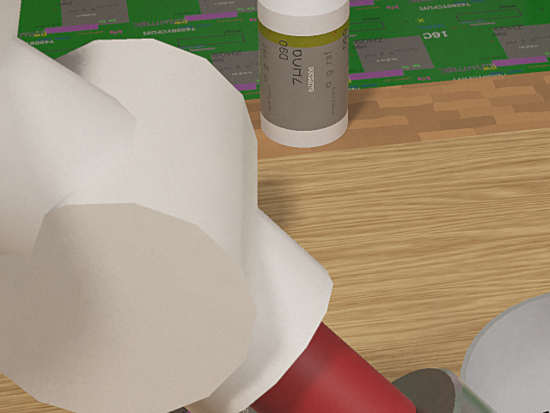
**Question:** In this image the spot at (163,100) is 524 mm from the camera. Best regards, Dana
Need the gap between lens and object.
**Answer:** 524 mm

